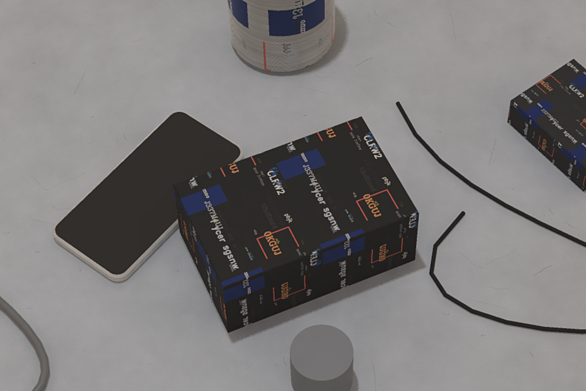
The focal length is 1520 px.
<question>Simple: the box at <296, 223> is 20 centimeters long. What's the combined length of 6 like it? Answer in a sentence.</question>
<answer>Going by the figure you gave, it's 120 centimeters.</answer>
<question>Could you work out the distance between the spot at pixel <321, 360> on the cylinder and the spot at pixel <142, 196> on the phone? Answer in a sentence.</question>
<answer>In the real scene, the spot at pixel <321, 360> on the cylinder and the spot at pixel <142, 196> on the phone are separated by 26.2 centimeters, point to point.</answer>
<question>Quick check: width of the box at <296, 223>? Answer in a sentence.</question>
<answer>Width-wise, the box at <296, 223> comes in at 14.1 centimeters.</answer>
